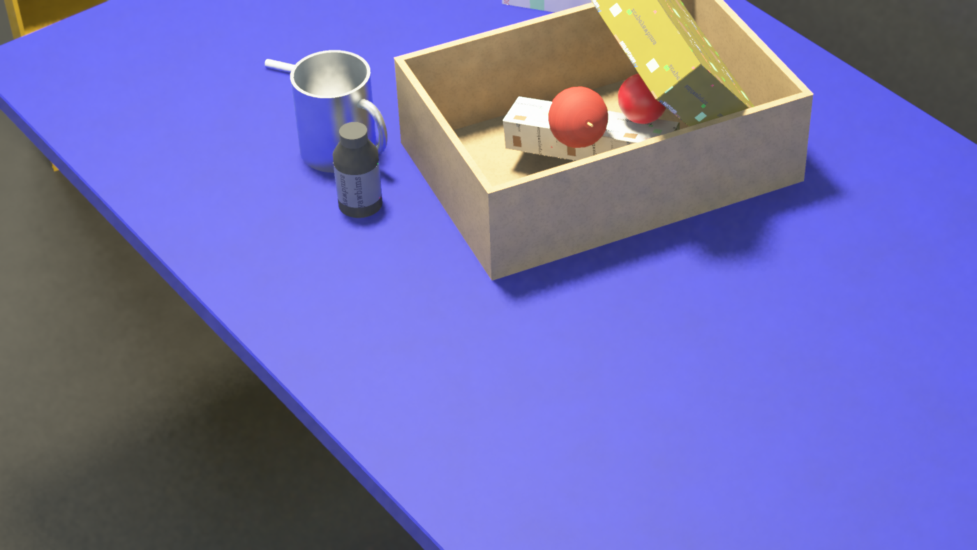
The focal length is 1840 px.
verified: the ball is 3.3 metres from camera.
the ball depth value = 3.3 metres.
